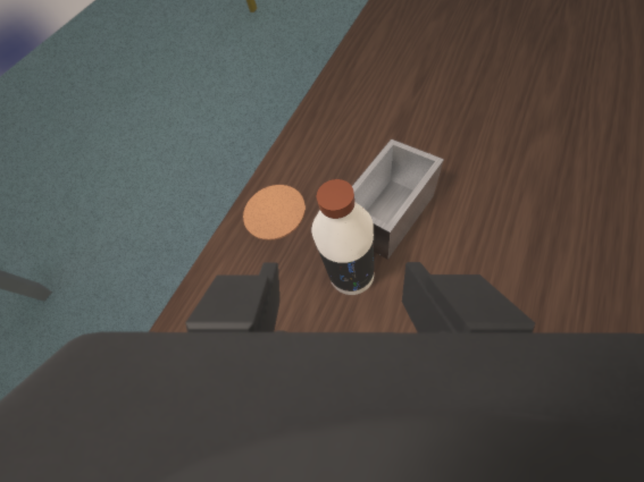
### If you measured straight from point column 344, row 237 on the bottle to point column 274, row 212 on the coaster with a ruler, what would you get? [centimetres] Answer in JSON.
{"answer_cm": 21.8}

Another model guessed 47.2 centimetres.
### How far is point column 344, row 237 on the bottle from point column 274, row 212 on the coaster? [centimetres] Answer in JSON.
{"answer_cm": 21.8}

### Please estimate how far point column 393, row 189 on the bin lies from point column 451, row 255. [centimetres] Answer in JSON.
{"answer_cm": 12.3}

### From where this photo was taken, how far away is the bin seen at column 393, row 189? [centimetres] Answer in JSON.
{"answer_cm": 43.8}

